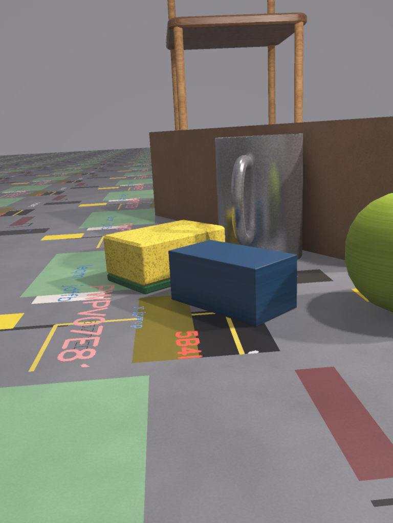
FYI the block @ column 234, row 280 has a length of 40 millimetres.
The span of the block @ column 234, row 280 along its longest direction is 40 millimetres.
